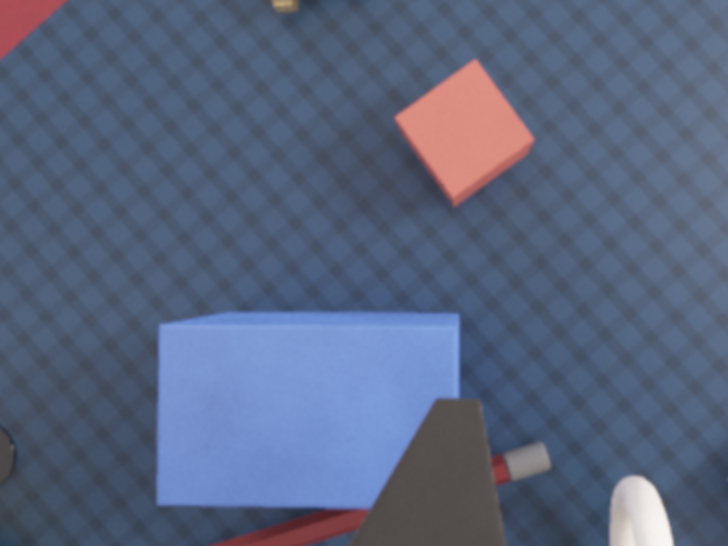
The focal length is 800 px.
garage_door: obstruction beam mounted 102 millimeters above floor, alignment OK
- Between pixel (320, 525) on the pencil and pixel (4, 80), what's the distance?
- 198 millimeters.
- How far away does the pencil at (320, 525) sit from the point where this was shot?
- 280 millimeters.
